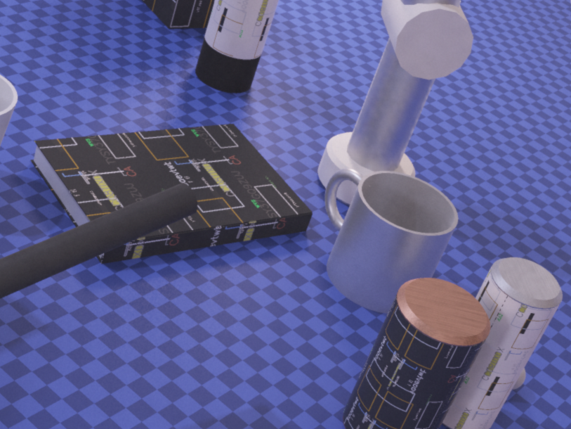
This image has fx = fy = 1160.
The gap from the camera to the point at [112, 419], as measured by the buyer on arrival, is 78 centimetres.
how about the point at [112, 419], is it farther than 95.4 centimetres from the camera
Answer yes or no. No.
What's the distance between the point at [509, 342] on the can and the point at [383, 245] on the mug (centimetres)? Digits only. 15.3
